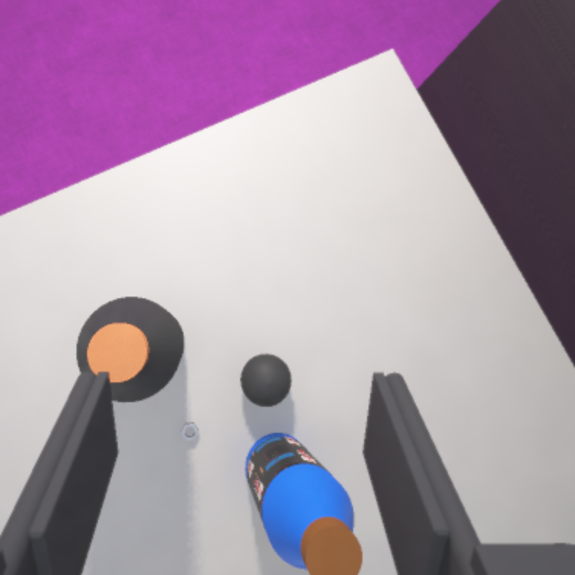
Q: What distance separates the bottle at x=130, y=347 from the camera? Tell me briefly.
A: The bottle at x=130, y=347 is at a depth of 25.2 centimeters.
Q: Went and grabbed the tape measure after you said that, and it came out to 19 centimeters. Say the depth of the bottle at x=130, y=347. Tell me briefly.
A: The distance between the lens and the bottle at x=130, y=347 is 19 centimeters.
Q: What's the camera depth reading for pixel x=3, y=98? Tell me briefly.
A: Pixel x=3, y=98 is at a depth of 73.6 centimeters.
